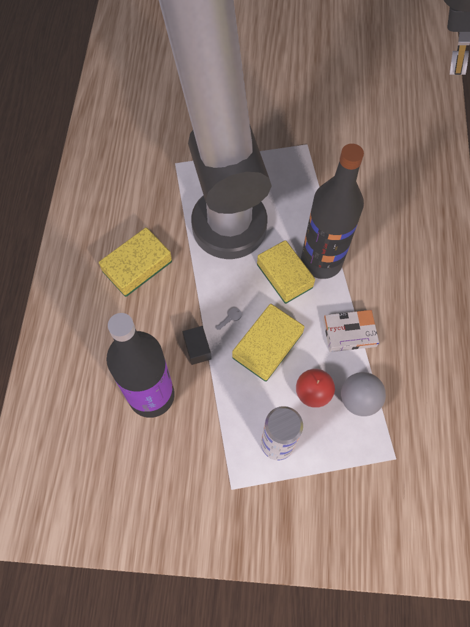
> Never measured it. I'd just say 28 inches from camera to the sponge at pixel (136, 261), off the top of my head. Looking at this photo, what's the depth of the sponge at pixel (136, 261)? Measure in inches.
41.3
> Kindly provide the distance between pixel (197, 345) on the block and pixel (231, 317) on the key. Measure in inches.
3.4
